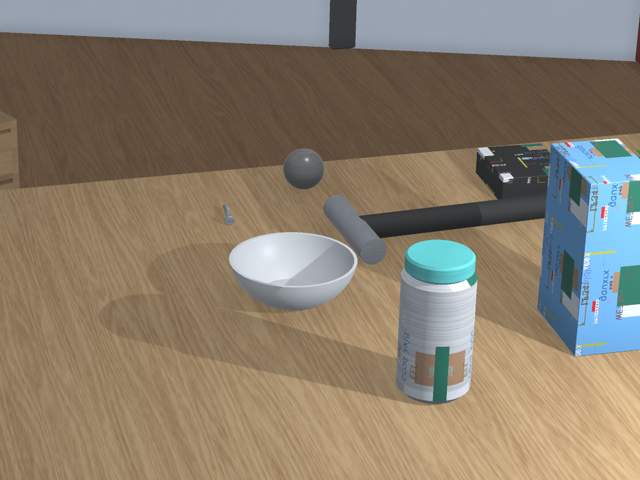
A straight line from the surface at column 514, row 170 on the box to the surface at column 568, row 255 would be 0.32 m long.
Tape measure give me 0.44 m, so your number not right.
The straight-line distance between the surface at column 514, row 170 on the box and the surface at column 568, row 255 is 0.44 m.
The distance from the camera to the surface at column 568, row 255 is 2.22 m.
